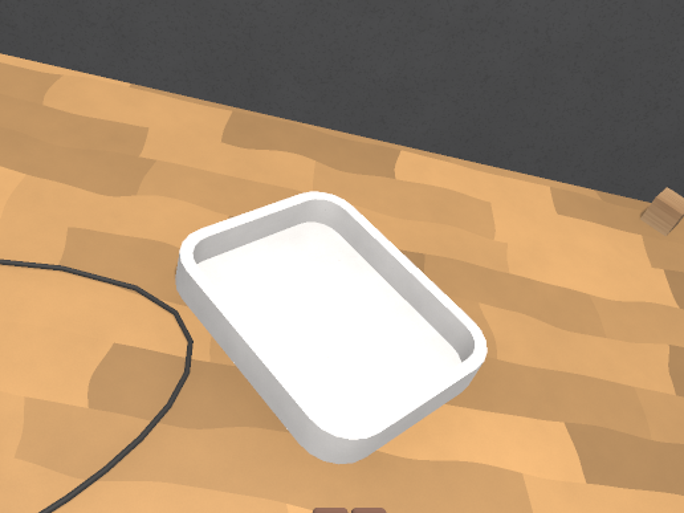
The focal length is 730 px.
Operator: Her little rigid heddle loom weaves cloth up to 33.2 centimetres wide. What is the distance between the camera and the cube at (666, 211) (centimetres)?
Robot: 59.2
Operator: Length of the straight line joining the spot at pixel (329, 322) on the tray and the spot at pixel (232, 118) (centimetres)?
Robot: 20.7
